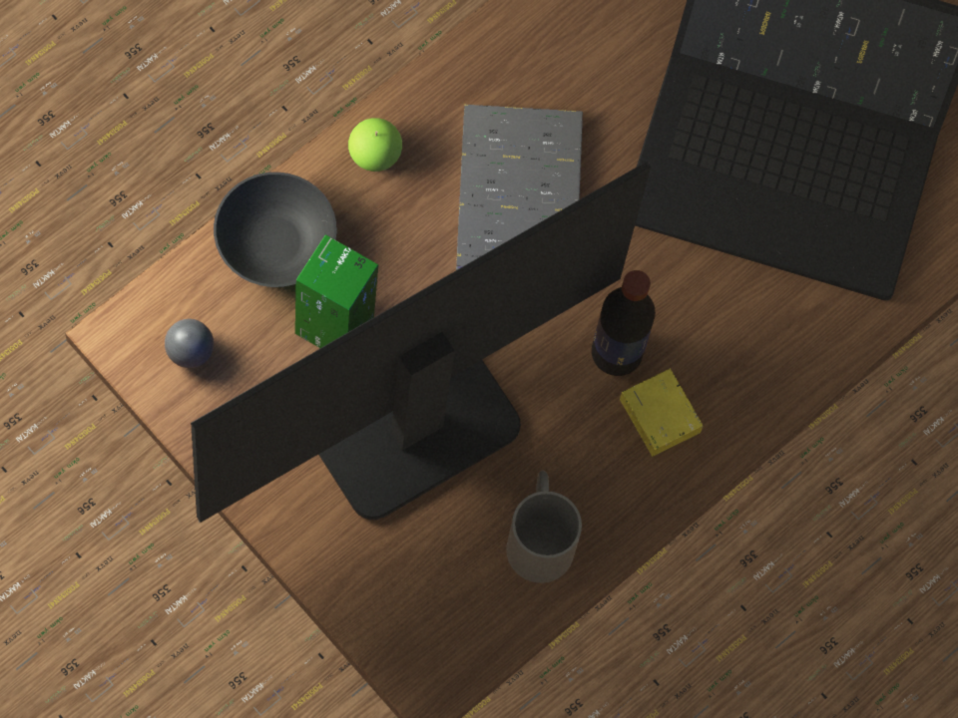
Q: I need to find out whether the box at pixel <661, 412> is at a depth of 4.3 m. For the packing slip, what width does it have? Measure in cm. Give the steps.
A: Distance from the camera ≈ 412.4 cm
Opposite edges: (636, 426), (686, 398)
Apparent size = √((686 − 636)² + (426 − 398)²) = 57 px
Focal length ≈ 3620 px
Physical size = distance from the camera × apparent size ÷ focal length = 412.4 × 57 ÷ 3620 = 6.5 cm
